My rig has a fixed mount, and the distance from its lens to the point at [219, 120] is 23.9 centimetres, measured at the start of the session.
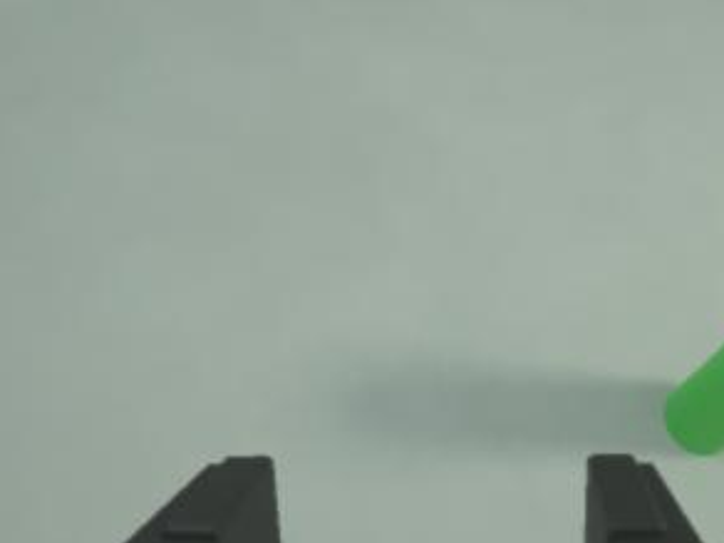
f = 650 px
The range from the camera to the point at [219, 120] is 23.9 centimetres.
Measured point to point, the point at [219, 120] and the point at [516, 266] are 11.2 centimetres apart.
